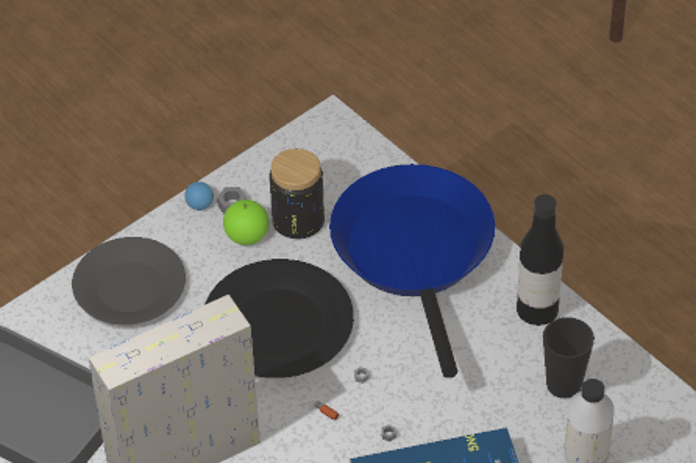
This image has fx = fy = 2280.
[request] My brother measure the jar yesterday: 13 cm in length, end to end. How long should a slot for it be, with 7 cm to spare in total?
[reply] 20 cm
